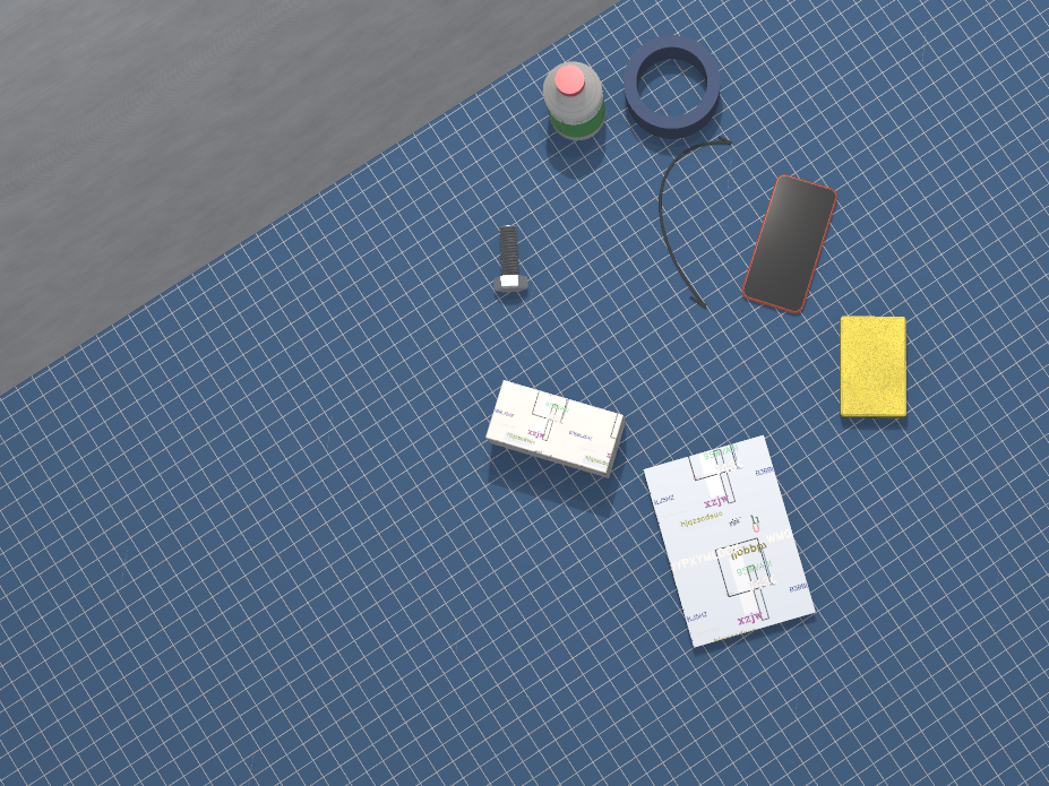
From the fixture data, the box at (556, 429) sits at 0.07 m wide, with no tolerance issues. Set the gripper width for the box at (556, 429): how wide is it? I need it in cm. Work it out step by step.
True size ≈ 7.0 cm, as given
There's nothing to calculate: the width is 7.0 cm.
